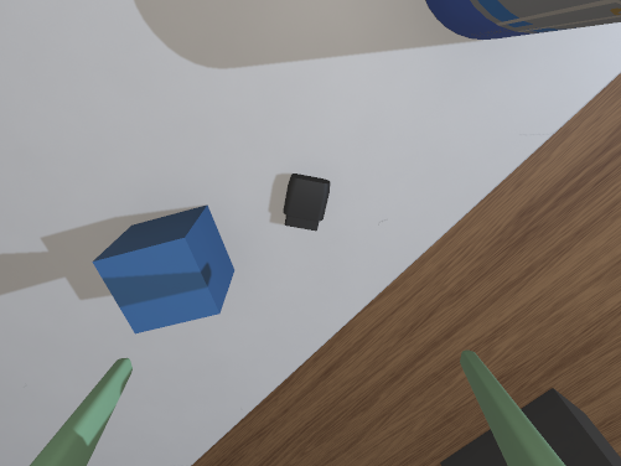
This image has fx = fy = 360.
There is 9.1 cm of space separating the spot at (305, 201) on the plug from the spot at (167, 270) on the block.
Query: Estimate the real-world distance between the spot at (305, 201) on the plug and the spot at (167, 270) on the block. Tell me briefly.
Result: 9.1 cm
